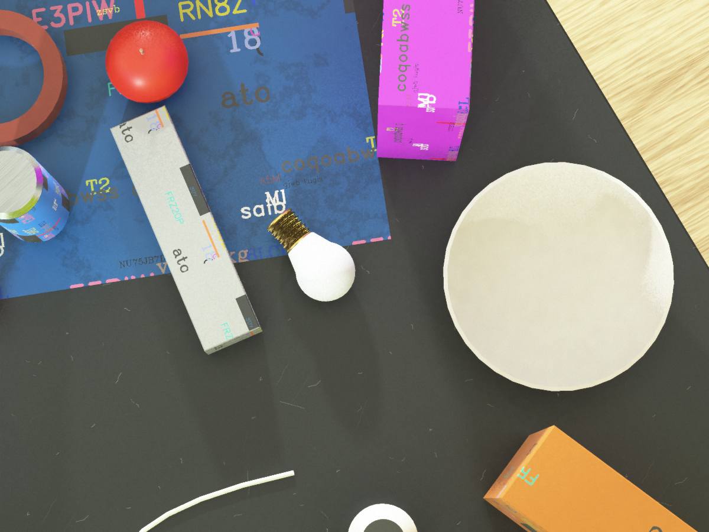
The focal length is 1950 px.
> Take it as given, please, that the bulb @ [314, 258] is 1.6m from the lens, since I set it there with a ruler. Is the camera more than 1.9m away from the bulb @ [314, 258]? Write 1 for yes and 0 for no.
0
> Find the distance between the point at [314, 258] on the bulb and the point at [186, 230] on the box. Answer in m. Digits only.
0.1
